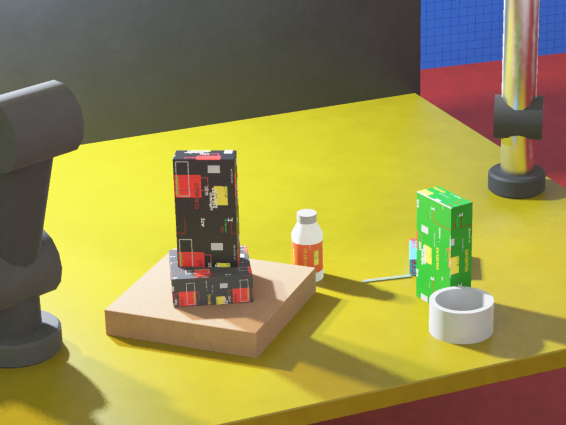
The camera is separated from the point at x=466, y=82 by 549 cm.
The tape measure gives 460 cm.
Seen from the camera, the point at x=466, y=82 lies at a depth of 460 cm.
